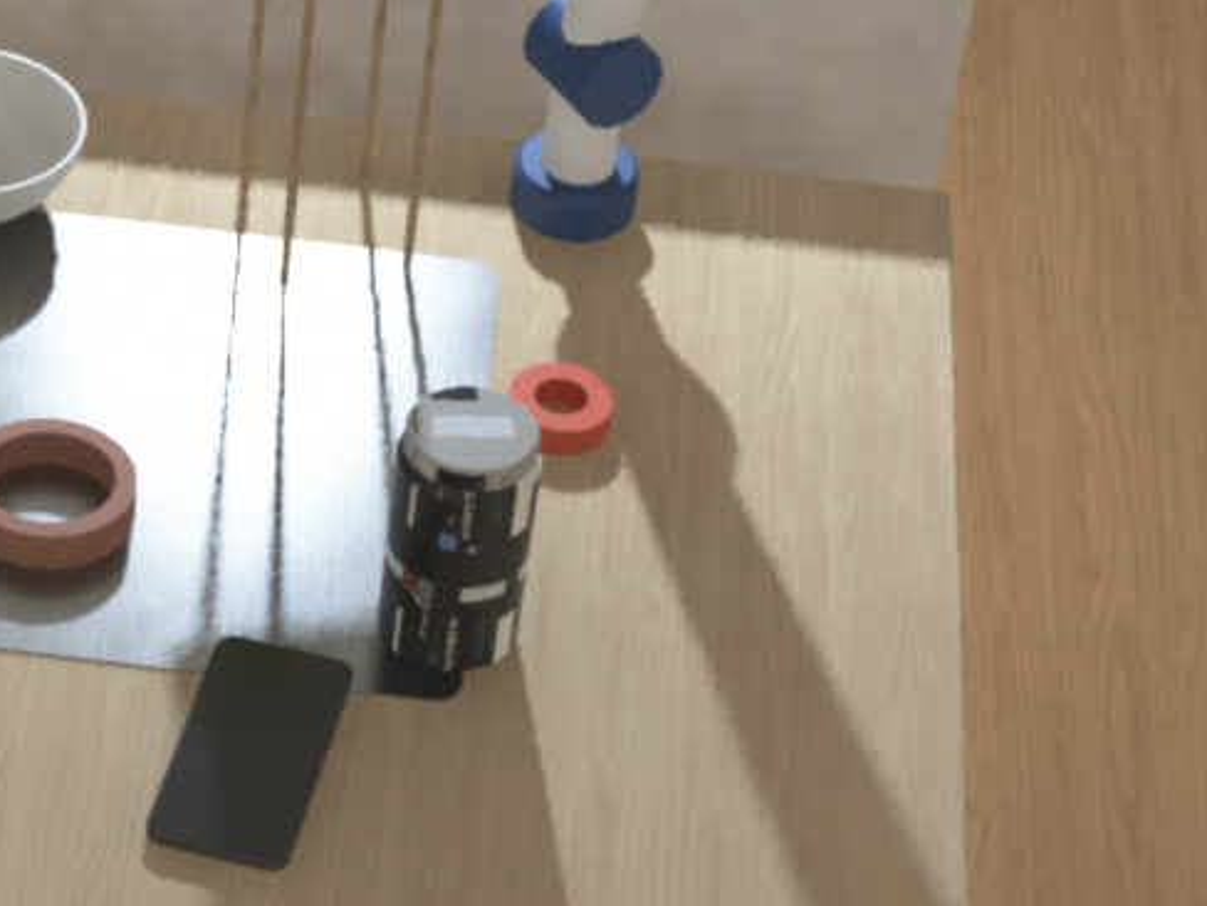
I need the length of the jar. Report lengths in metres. Looks like 0.16 m.
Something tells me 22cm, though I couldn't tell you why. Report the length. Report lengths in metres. Around 0.16 m long.
